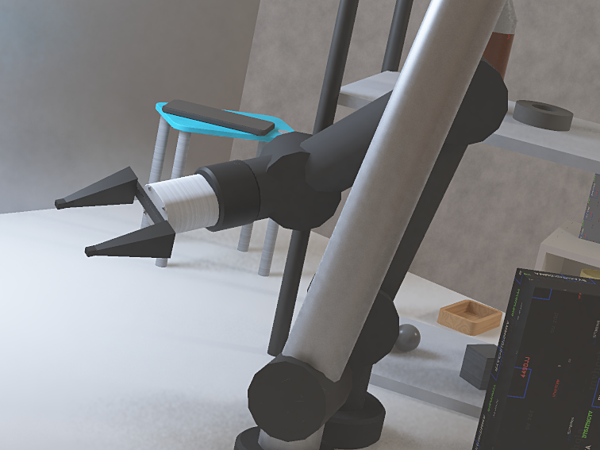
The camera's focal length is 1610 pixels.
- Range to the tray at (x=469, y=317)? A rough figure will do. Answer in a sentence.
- The distance between the lens and the tray at (x=469, y=317) is 2.3 m.
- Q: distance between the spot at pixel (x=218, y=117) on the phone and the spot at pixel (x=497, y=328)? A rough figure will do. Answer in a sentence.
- As the crow flies, the spot at pixel (x=218, y=117) on the phone to the spot at pixel (x=497, y=328) is 0.5 m.
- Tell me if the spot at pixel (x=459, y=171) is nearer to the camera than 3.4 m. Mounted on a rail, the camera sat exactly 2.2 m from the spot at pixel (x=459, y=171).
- yes
